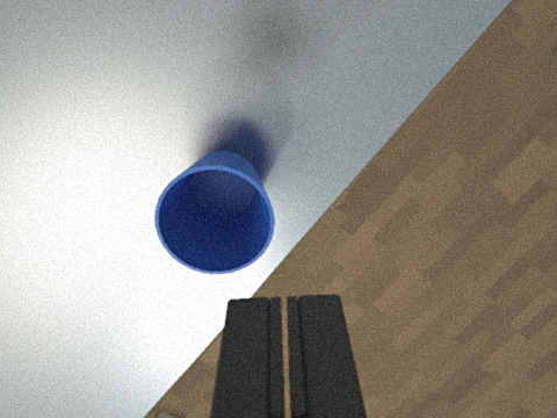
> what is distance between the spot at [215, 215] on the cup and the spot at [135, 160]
8.1 centimetres
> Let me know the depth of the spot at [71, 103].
40.7 centimetres
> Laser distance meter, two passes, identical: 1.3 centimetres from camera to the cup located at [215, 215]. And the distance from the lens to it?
I think there's been a mix-up: it looks like 44 centimetres, not 1.3 centimetres.
